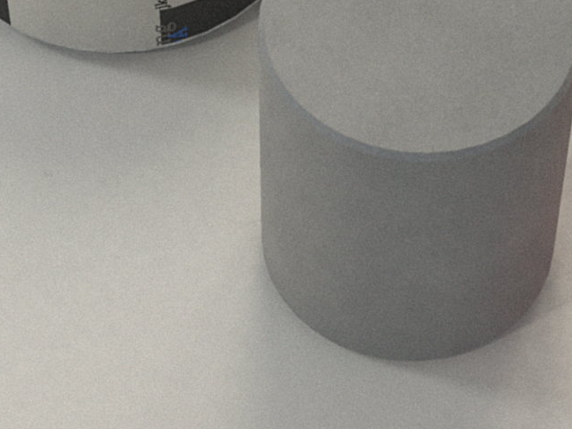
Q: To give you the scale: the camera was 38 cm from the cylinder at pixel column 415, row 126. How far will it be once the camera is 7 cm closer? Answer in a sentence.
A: Going by the figure you gave, it's 31 cm.
